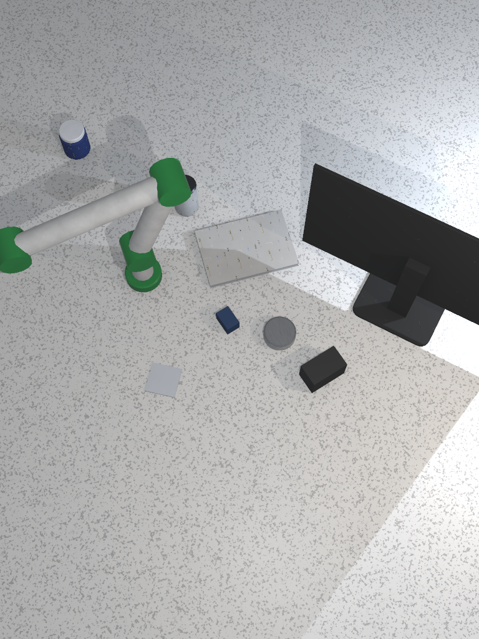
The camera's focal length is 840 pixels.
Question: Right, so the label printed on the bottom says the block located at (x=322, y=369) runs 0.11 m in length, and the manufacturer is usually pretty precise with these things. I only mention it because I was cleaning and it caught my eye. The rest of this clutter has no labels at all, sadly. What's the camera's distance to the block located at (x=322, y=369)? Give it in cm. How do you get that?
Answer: Actual span ≈ 11.0 cm (from the question)
Endpoints: (303, 381), (341, 357)
Span in the image = √((341 − 303)² + (381 − 357)²) = 45 px
Depth = focal length × actual span / span in the image = 840 × 11.0 / 45 = 205.3 cm
